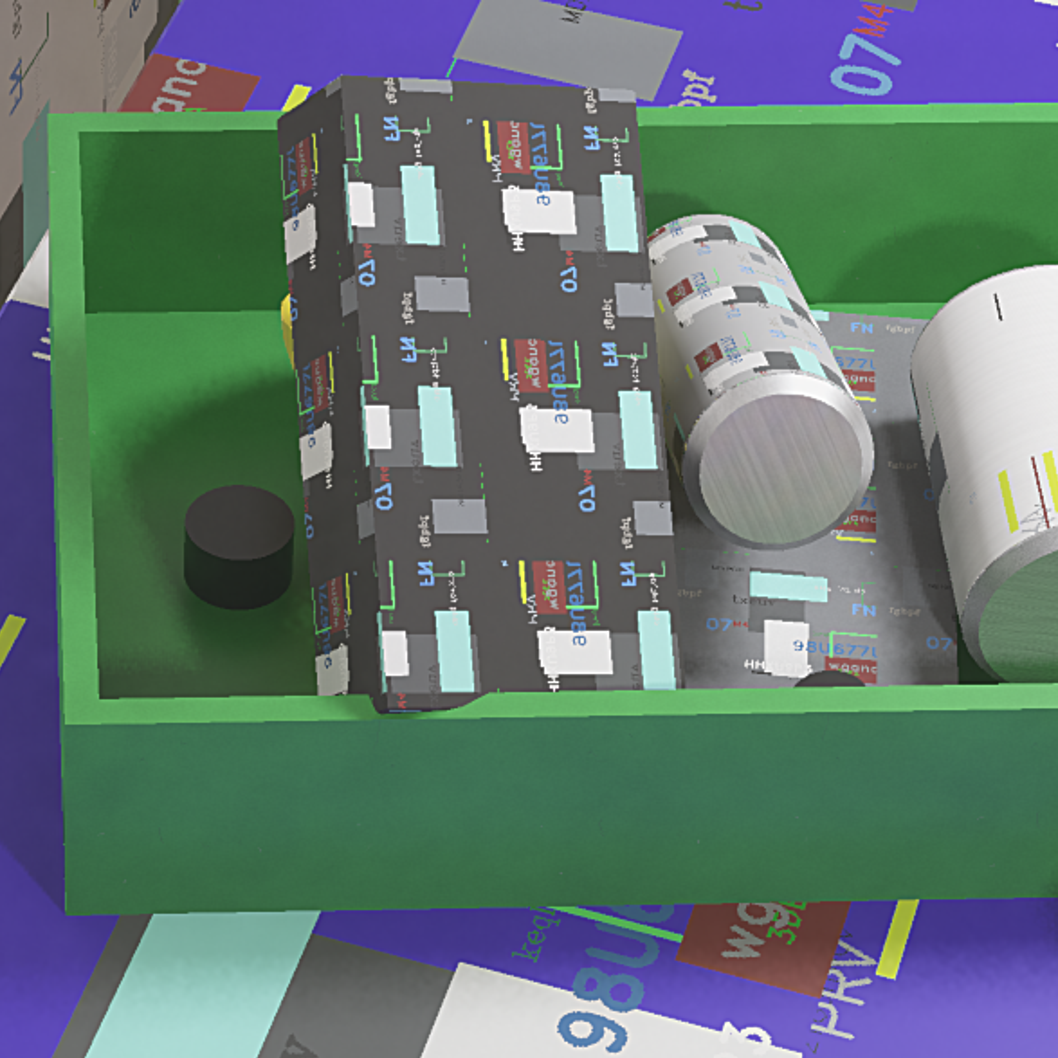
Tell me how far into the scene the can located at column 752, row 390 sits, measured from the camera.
1.194 m
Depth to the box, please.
1.177 m
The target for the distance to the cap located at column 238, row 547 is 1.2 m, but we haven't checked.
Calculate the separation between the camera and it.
1.276 m
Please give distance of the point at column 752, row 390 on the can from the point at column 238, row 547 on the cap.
0.167 m
